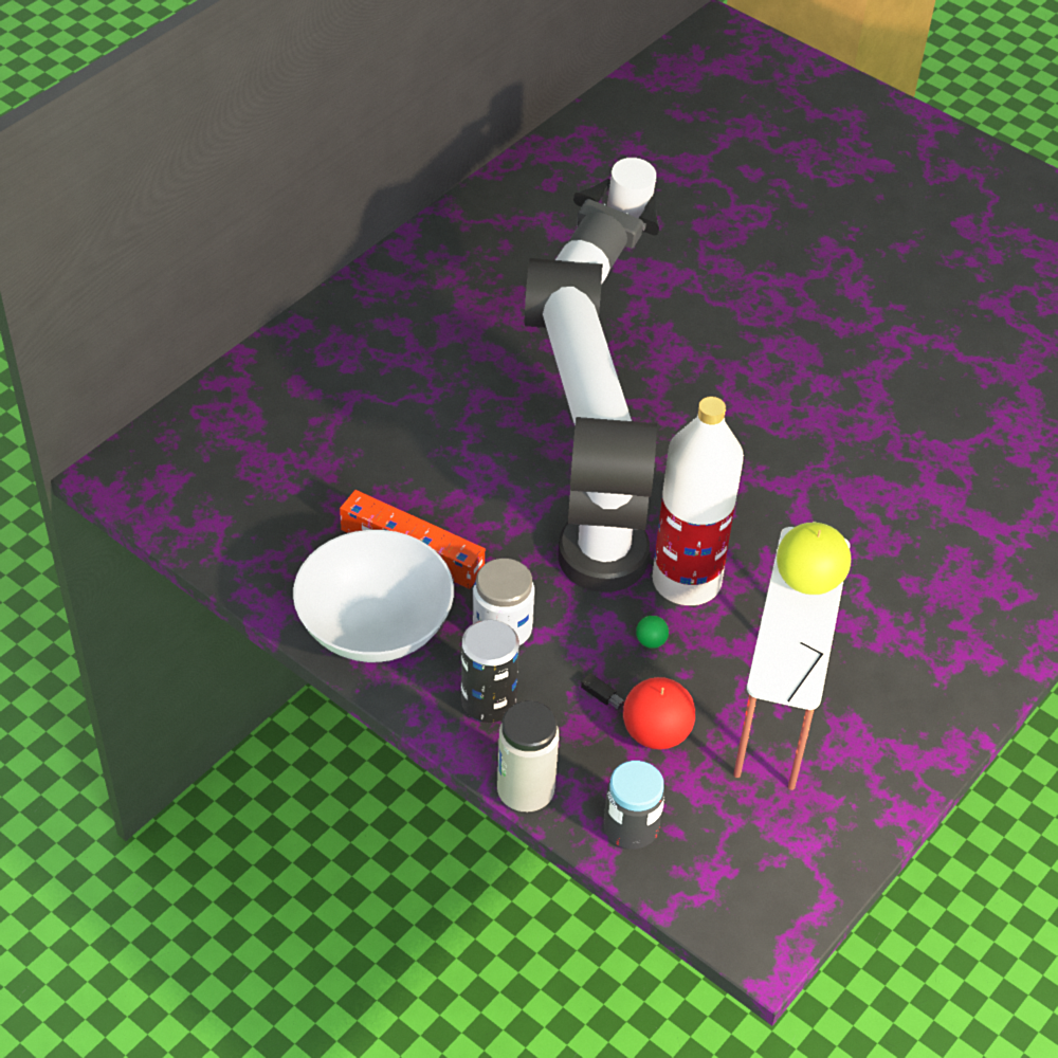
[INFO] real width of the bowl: 0.18 meters.
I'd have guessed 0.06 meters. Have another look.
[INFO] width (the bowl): 0.18 meters.
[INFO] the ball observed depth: 2.41 meters.
